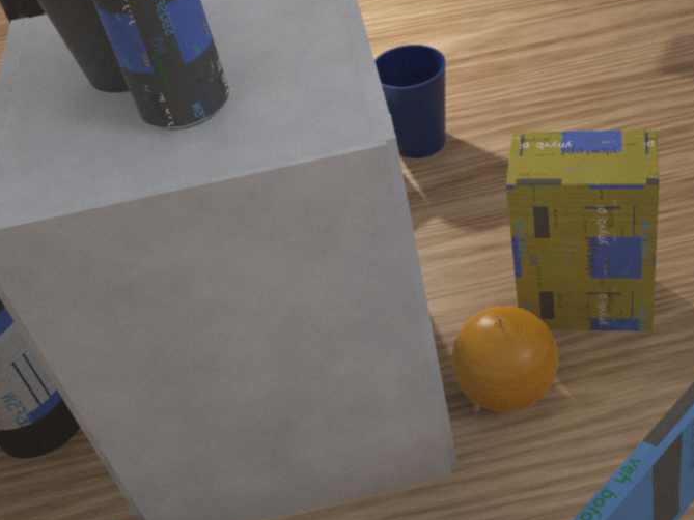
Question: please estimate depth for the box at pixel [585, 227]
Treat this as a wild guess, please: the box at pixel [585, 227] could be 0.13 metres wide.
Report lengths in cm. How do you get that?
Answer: True size ~ 11.0 cm
Opposite edges: (510, 230), (657, 230)
Size in pixels = 657 - 510 = 147 px
Focal length ~ 980 px
Depth = focal length * true size / size in pixels = 980 * 11.0 / 147 = 73.3 cm
